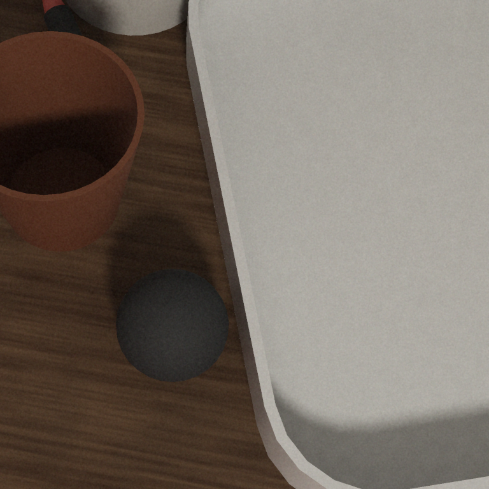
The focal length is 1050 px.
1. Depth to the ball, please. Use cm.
46.2 cm.
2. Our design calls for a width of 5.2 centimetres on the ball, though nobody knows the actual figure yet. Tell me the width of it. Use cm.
5.1 cm.
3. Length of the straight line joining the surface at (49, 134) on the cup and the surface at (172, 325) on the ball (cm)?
13.4 cm.
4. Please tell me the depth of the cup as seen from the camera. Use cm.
53.7 cm.
